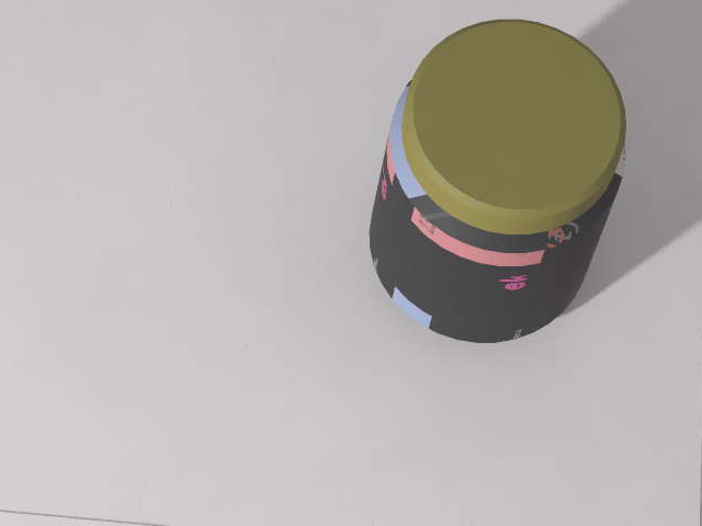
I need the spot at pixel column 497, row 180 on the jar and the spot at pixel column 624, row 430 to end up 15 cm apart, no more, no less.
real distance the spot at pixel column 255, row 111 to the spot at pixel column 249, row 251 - 4.9 cm
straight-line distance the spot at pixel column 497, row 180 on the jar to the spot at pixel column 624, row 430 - 11.5 cm
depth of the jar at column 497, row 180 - 87.9 cm
